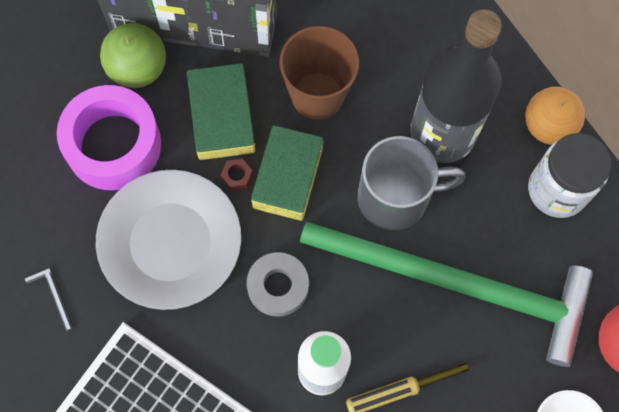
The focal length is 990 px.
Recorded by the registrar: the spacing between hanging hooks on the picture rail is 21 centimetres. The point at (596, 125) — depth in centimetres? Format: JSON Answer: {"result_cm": 162.2}
